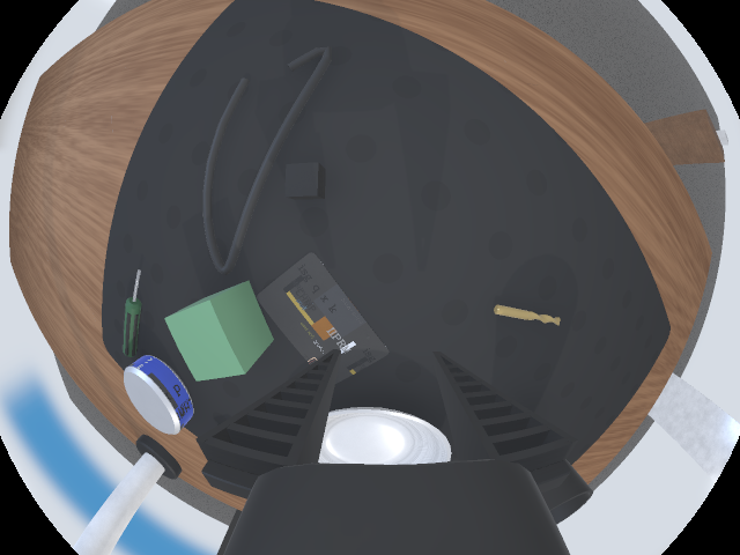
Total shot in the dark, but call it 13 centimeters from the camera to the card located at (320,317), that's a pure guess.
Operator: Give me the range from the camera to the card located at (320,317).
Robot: about 16.2 centimeters
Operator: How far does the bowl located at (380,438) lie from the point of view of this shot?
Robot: about 18.2 centimeters
